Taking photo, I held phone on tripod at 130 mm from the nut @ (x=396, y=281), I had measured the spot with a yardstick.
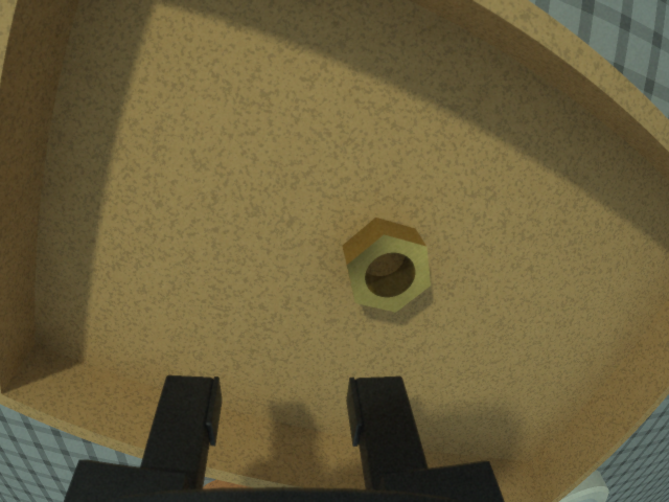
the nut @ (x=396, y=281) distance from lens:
130 mm
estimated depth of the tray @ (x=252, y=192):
118 mm
